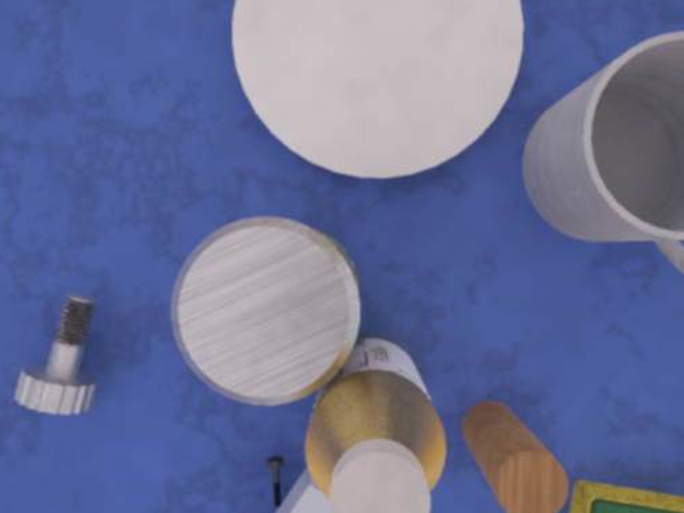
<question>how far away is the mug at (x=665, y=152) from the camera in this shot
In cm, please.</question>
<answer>34 centimetres</answer>
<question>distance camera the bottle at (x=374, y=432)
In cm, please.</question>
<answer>20.6 centimetres</answer>
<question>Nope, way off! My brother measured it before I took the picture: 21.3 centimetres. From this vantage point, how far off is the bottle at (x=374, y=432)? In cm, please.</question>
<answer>21.3 centimetres</answer>
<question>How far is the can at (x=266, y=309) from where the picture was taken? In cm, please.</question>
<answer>24.9 centimetres</answer>
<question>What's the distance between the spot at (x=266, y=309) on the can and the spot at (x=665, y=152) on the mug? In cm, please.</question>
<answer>25.1 centimetres</answer>
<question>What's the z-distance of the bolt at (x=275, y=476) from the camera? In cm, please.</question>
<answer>35.8 centimetres</answer>
